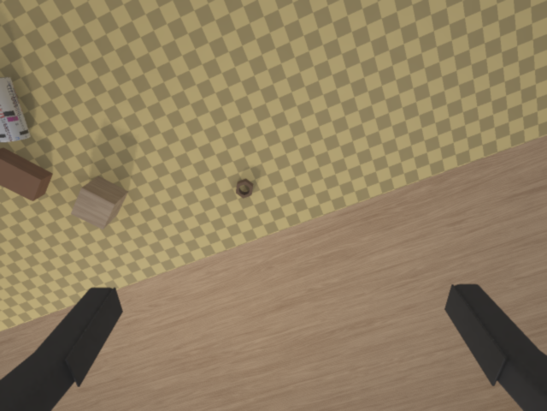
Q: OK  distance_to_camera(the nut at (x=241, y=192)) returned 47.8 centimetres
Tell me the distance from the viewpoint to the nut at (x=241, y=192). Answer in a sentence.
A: No need to estimate: it's 47.8 centimetres.
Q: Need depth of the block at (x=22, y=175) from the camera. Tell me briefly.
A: 44.4 centimetres from the camera.
